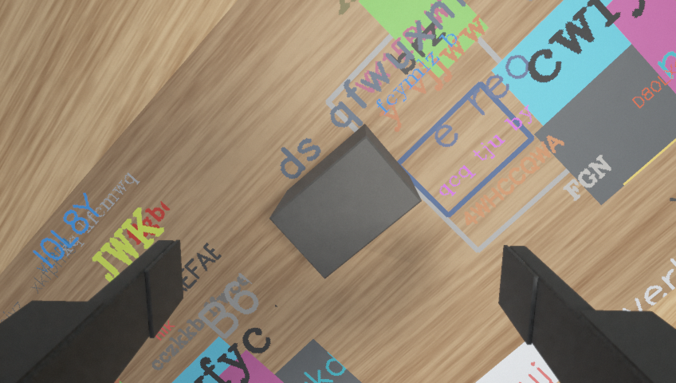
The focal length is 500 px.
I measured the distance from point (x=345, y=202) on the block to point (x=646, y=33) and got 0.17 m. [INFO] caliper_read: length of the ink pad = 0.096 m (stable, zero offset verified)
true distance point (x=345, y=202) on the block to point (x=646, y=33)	0.17 m
